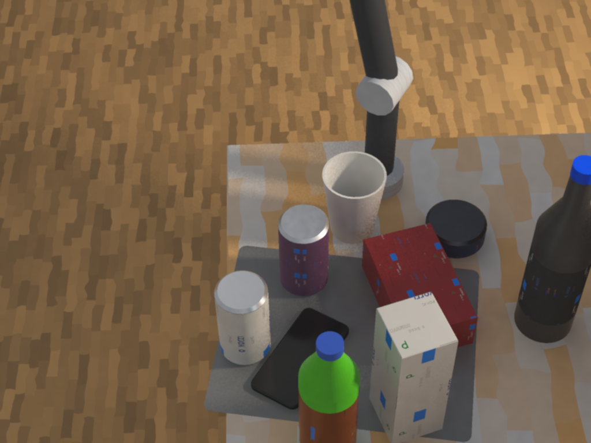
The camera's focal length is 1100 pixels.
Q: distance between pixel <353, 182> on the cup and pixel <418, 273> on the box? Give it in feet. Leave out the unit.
0.6
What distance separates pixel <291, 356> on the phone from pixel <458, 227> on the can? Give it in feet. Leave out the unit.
1
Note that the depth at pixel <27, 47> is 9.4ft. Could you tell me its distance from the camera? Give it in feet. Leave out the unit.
9.4
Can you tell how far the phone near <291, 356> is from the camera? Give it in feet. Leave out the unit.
4.6
